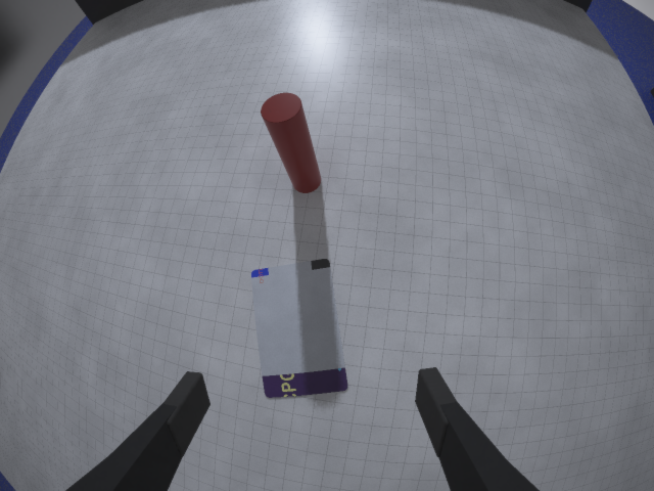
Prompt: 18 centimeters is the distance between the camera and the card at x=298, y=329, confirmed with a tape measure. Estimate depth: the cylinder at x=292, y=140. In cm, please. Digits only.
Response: 14.8

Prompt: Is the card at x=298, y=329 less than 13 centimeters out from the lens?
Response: no

